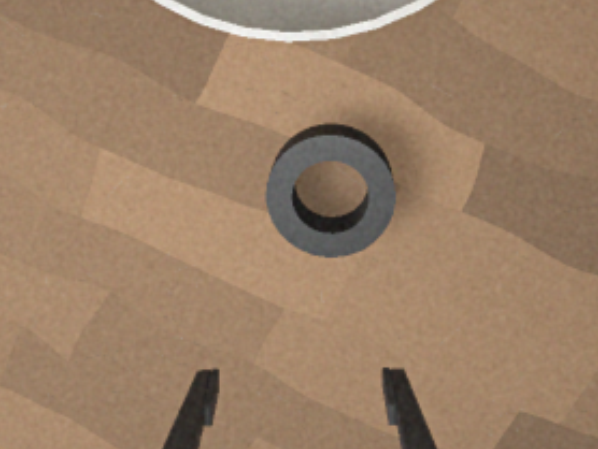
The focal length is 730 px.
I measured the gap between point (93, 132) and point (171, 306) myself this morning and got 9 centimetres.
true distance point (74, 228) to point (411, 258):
16 centimetres
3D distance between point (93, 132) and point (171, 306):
9 centimetres
